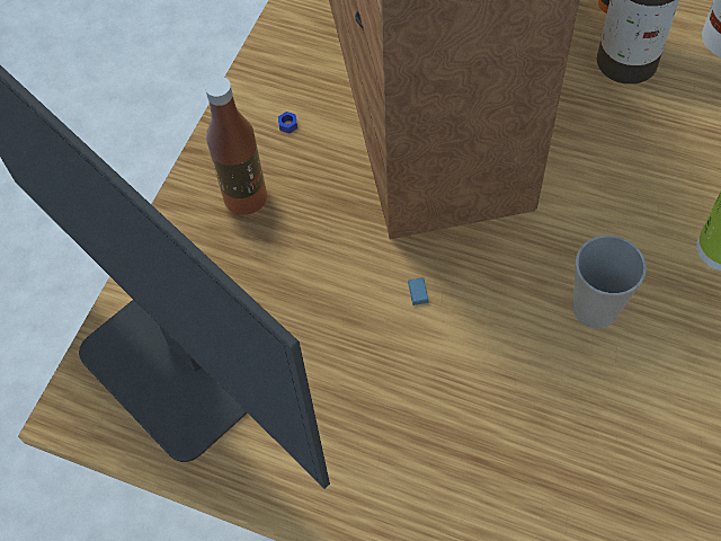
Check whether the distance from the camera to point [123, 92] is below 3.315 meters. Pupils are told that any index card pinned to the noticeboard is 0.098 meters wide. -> yes
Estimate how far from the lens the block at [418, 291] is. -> The distance from the camera to the block at [418, 291] is 1.285 meters.
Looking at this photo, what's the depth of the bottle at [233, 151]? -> Along the camera's viewing axis, the bottle at [233, 151] is 1.244 meters out.
